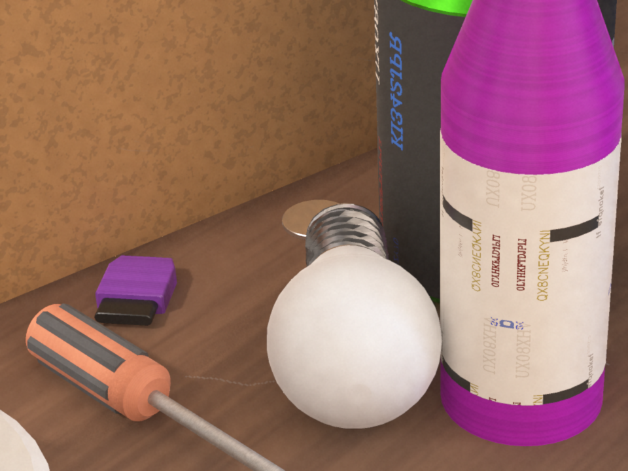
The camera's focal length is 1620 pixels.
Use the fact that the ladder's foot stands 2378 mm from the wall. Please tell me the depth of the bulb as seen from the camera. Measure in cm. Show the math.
Physical span ~ 4.8 cm
Edges: (272, 370), (414, 277)
Span in pixels = sqrt((414 - 272)**2 + (370 - 277)**2) = 170 px
Depth = focal length * physical span / span in pixels = 1620 * 4.8 / 170 = 45.7 cm
